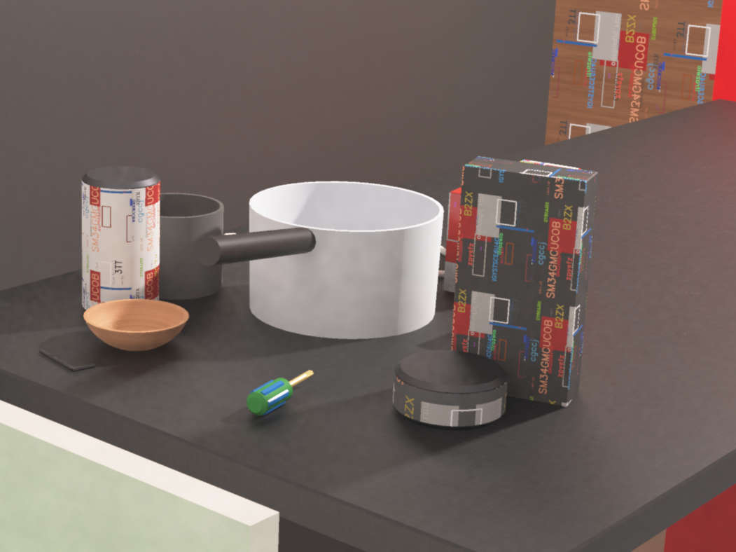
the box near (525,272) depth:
1.26 m
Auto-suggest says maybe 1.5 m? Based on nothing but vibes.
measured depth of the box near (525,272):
1.26 m
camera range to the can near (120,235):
1.397 m
